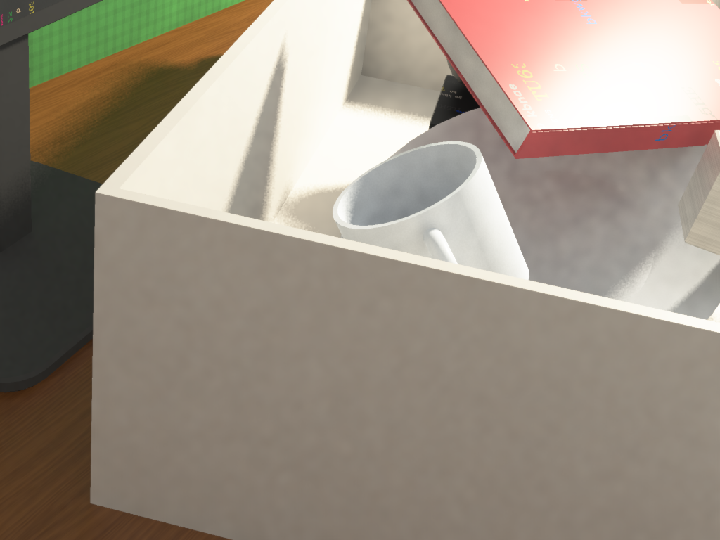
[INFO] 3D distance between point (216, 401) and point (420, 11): 32.1cm
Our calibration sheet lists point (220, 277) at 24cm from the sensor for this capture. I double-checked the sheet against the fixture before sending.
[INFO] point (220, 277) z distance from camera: 24cm
